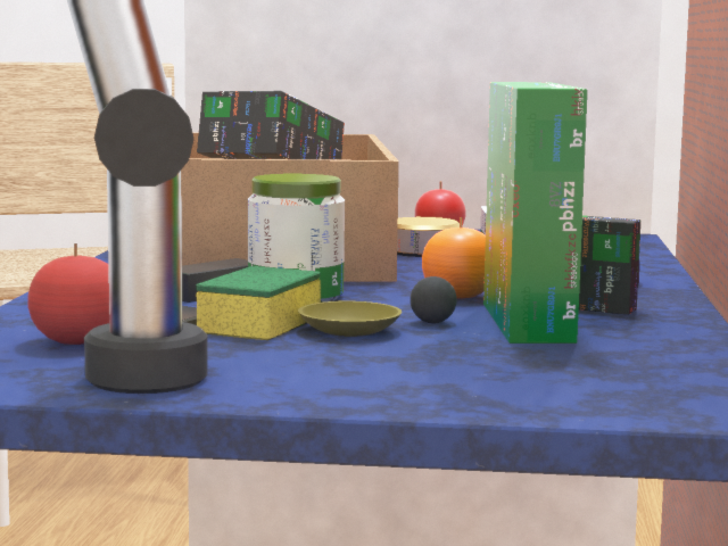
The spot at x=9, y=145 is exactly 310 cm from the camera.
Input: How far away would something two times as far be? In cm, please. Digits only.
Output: 620
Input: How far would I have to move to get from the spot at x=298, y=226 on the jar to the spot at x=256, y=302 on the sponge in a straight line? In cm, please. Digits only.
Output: 16.3
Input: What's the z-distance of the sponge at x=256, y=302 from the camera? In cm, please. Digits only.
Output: 119
